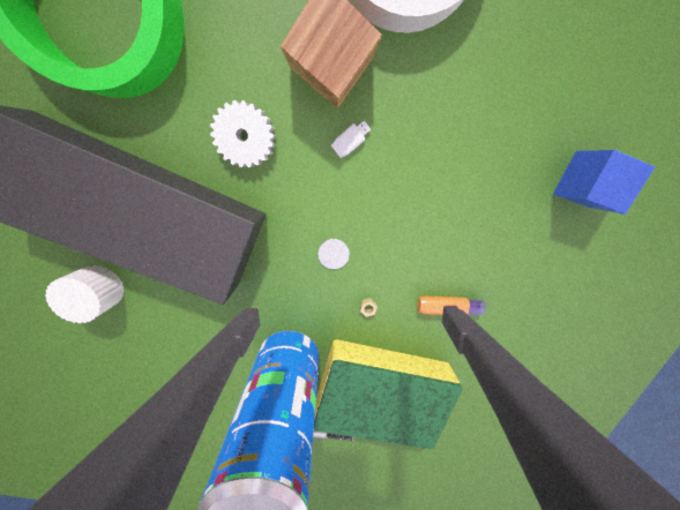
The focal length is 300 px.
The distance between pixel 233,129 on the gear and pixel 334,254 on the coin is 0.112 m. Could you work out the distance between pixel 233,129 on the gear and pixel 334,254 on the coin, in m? 0.112 m
